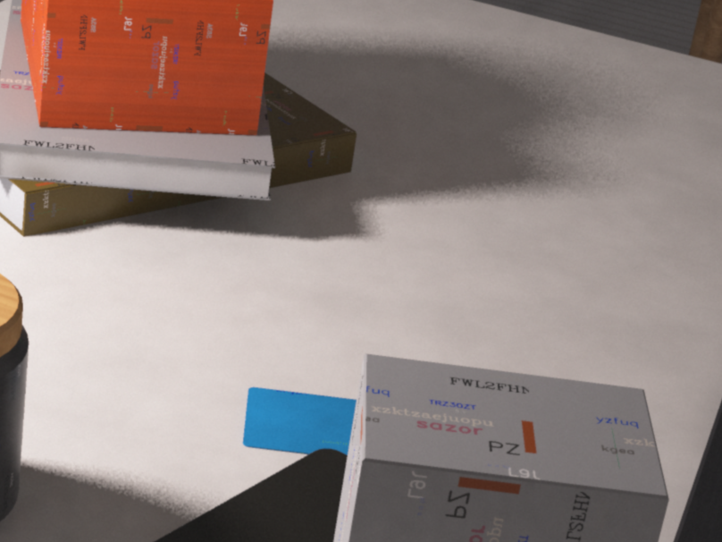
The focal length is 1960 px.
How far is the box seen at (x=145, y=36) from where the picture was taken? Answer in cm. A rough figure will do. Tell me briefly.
The box seen at (x=145, y=36) sits about 108 centimetres away.
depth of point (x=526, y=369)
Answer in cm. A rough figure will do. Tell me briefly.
102 centimetres from the camera.
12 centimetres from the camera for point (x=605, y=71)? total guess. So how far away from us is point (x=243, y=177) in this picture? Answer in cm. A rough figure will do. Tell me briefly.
109 centimetres.
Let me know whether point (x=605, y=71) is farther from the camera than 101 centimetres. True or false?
true
